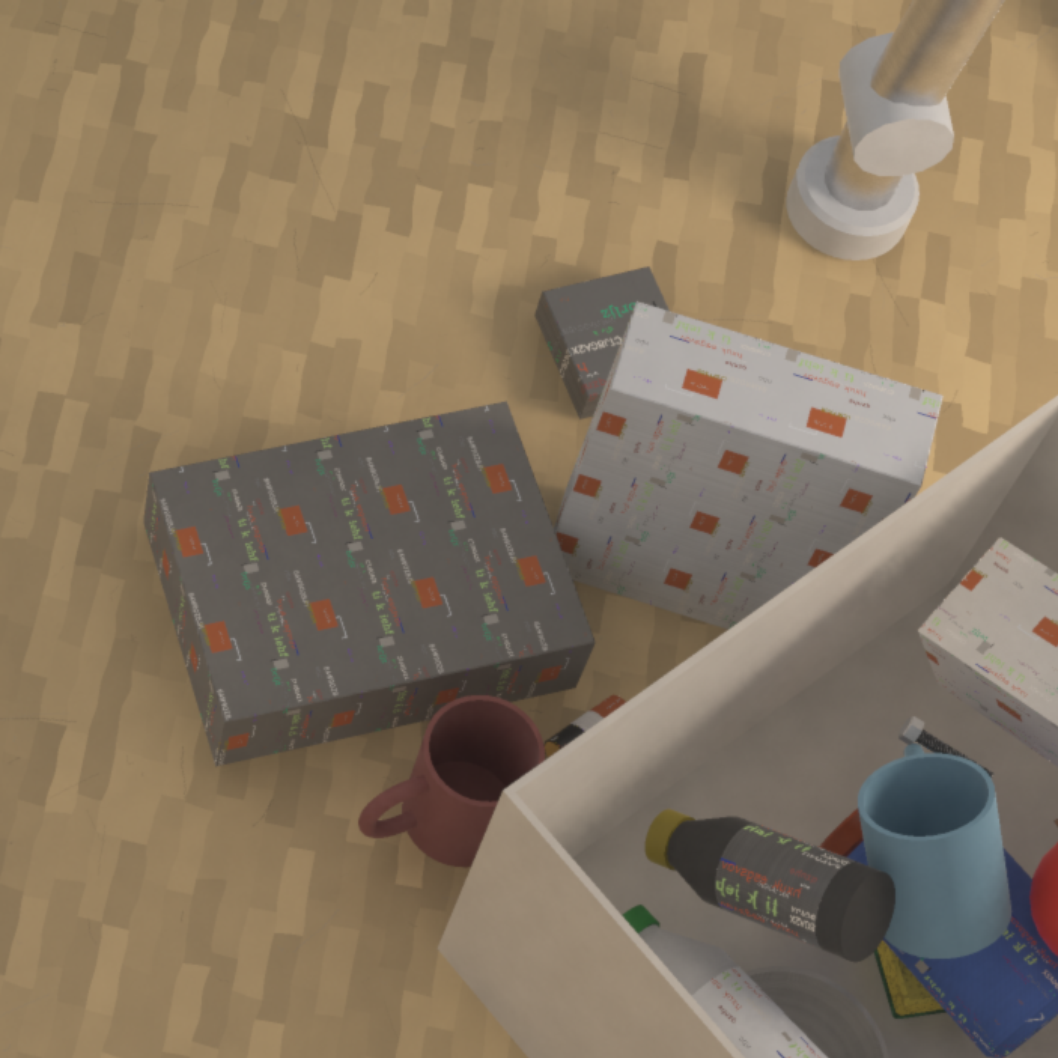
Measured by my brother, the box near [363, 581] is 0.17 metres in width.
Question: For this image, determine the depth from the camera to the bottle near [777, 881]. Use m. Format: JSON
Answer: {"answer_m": 1.13}

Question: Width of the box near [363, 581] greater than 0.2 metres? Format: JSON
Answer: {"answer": false}

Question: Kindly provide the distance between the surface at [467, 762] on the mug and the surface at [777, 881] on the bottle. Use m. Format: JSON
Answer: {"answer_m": 0.18}

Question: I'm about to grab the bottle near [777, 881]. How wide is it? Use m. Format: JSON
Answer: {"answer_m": 0.03}

